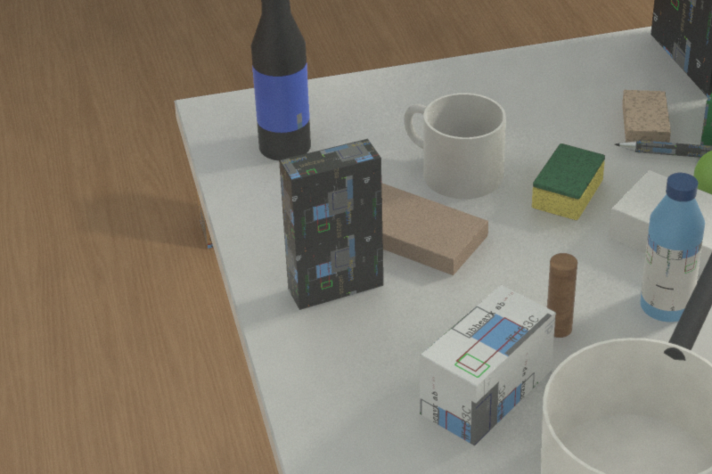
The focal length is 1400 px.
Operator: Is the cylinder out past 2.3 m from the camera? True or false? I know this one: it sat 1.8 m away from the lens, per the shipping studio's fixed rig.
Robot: False.
